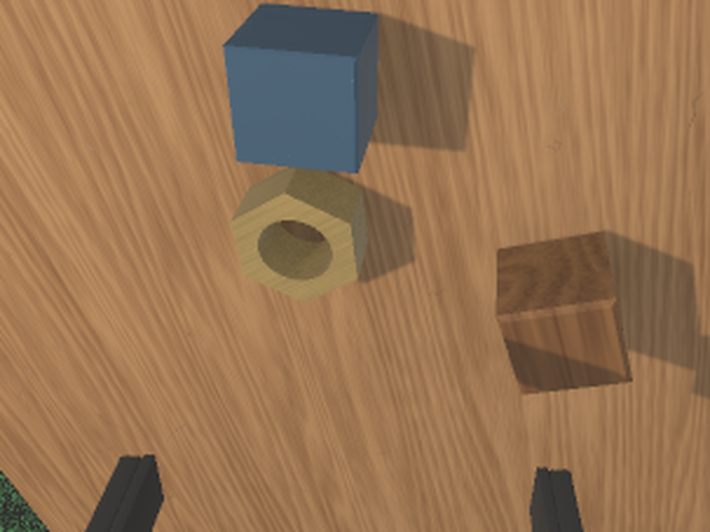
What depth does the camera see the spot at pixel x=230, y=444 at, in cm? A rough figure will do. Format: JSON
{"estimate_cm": 28}

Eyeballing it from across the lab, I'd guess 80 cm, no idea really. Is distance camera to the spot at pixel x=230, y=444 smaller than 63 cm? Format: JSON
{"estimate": true}

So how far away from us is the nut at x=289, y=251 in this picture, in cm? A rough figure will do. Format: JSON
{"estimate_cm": 20}

